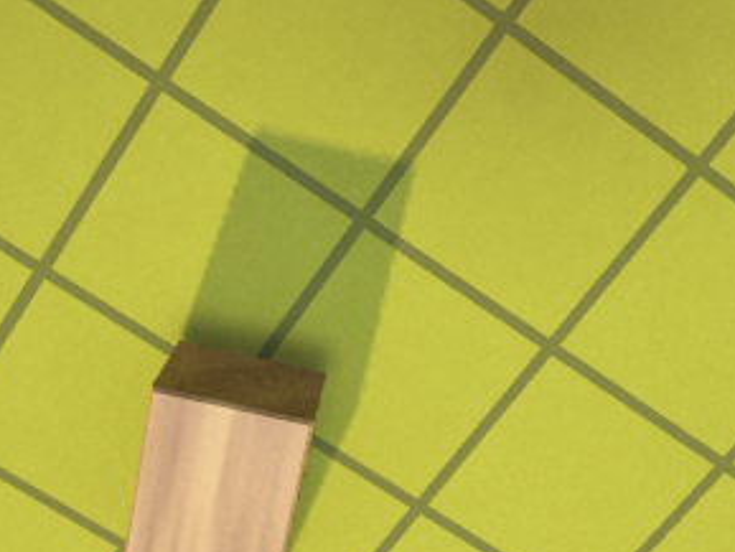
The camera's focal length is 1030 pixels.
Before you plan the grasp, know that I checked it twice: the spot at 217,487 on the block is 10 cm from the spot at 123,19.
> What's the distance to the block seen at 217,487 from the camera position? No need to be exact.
22 cm.
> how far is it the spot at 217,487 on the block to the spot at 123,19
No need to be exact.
10 cm.
